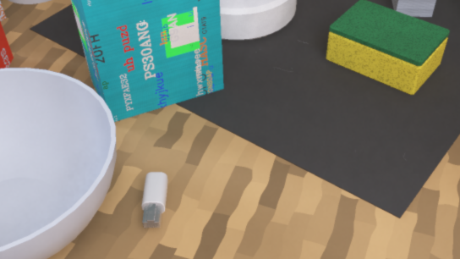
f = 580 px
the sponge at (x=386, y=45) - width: 6.6 centimeters
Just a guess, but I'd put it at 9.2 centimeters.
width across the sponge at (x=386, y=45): 6.6 centimeters
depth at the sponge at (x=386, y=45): 48.8 centimeters
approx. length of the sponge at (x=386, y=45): 10 centimeters
